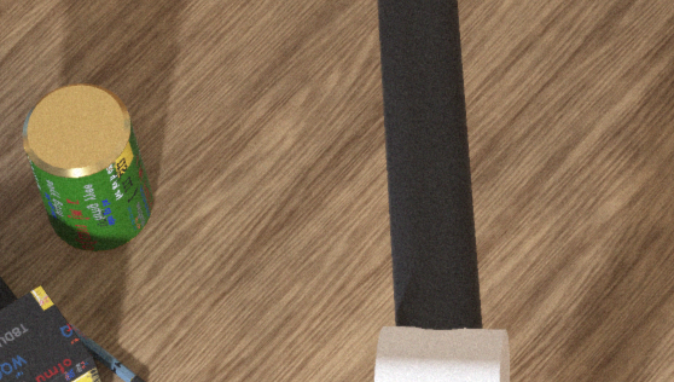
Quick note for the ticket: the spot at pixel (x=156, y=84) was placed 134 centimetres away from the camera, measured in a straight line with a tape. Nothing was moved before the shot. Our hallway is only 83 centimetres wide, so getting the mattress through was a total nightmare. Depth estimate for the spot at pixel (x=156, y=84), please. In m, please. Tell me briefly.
It's 1.34 m away.
